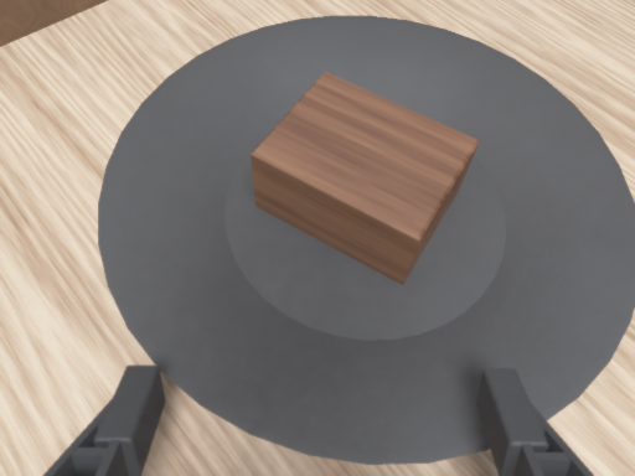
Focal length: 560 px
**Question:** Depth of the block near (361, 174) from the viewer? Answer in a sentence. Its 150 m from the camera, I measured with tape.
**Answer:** That 150 m doesn't fit this picture. I'd estimate 154 mm.

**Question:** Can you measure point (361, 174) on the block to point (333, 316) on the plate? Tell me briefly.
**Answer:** 42 mm

